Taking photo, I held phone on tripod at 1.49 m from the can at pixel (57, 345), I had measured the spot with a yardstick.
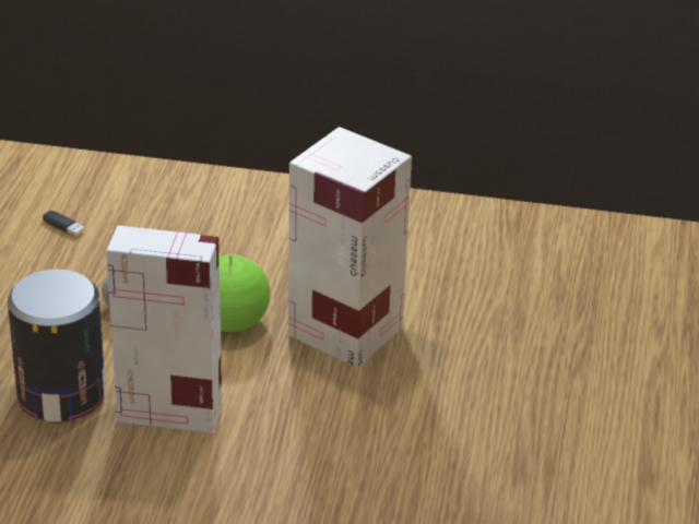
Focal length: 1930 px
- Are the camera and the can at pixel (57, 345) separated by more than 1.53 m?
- no
